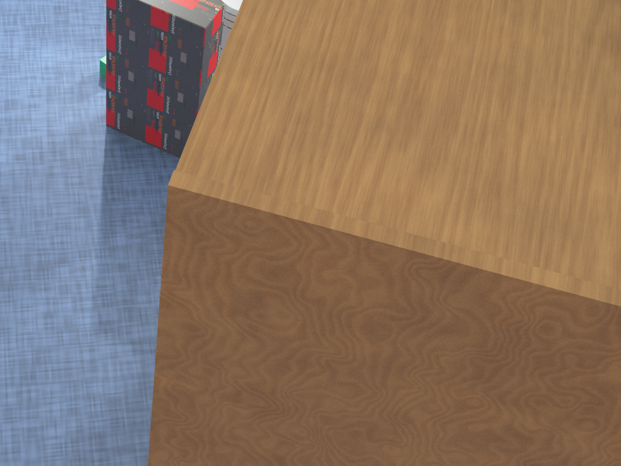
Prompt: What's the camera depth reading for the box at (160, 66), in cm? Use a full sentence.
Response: The camera sees the box at (160, 66) at a depth of 105.3 centimeters.

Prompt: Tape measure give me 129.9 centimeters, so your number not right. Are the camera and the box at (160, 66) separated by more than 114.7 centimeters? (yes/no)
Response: yes

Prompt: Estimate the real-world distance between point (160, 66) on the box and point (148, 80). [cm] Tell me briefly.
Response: Straight-line distance, point (160, 66) on the box to point (148, 80): 3.3 centimeters.

